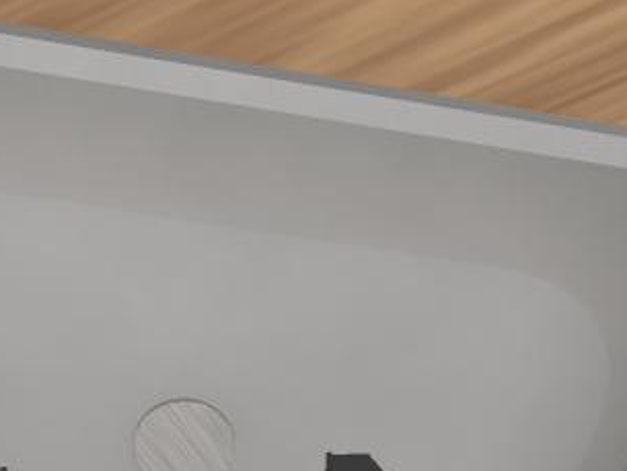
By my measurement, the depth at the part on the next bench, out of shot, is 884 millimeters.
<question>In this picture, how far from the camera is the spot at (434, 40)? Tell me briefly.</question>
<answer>164 millimeters.</answer>
